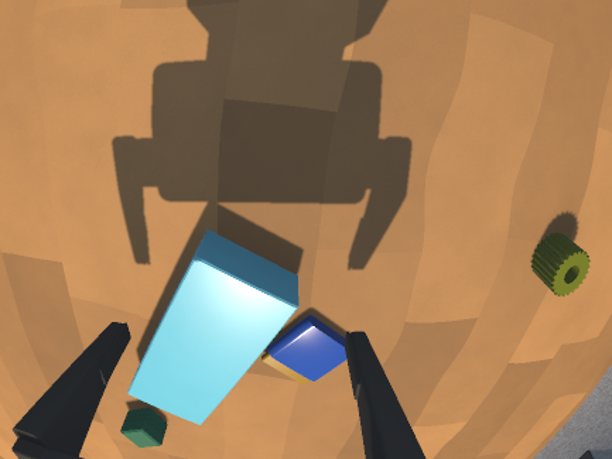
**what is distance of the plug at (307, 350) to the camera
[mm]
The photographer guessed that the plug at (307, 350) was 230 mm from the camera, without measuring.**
That's 185 mm.

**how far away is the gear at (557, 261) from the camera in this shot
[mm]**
That's 156 mm.

